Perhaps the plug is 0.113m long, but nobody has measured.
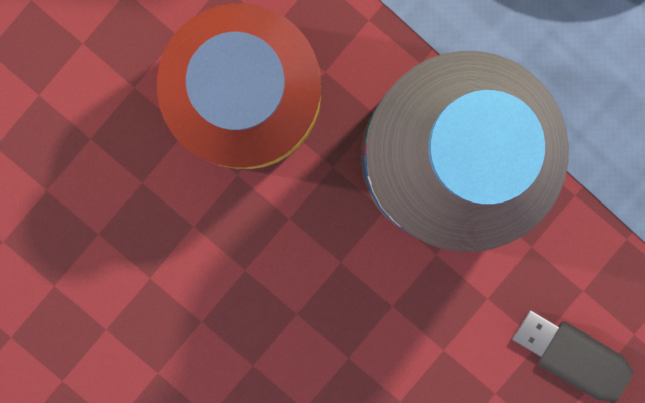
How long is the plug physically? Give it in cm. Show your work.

Distance from the camera ≈ 91.3 cm
Edges: (520, 324), (625, 387)
Apparent size = √((625 - 520)² + (387 - 324)²) = 122 px
Focal length ≈ 2620 px
True size = distance from the camera × apparent size / focal length = 91.3 × 122 / 2620 = 4.3 cm
